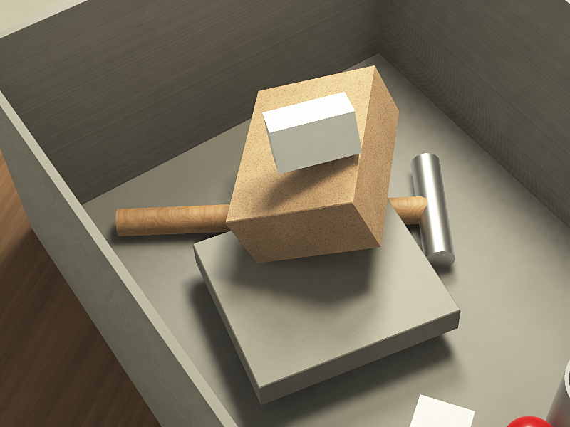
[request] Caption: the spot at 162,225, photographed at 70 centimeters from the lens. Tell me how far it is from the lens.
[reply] 70 centimeters
